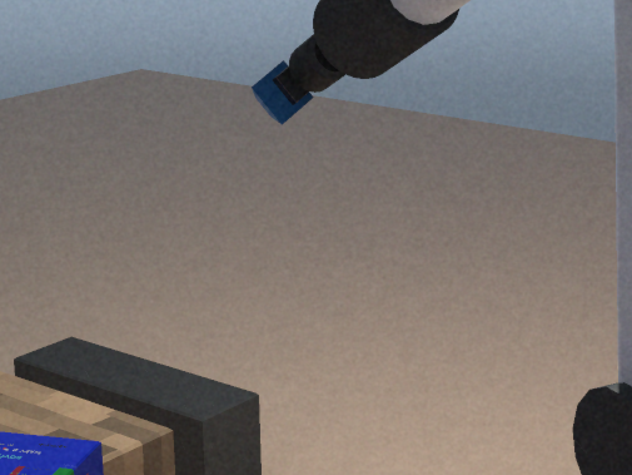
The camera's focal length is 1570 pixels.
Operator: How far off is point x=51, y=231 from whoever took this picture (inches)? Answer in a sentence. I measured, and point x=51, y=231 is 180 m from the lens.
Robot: About 179 inches, going by the photo. Is 180 m a typo?
